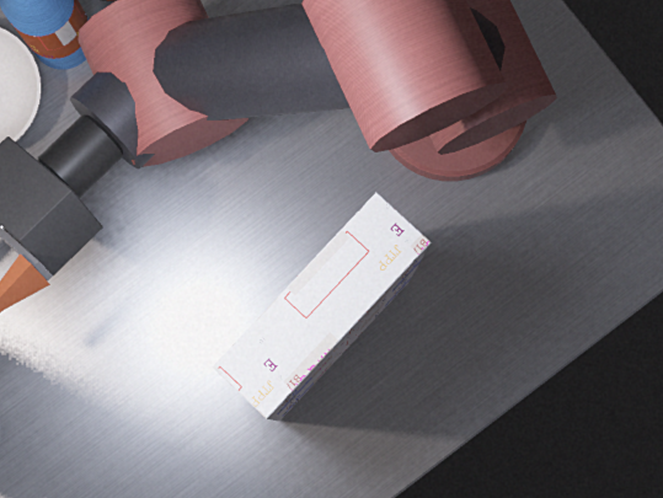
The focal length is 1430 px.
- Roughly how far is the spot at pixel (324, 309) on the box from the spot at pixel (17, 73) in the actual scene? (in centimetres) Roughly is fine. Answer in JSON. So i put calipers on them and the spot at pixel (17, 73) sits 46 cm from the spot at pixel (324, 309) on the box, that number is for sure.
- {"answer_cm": 46}
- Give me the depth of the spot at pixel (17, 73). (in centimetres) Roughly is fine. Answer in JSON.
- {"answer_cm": 132}
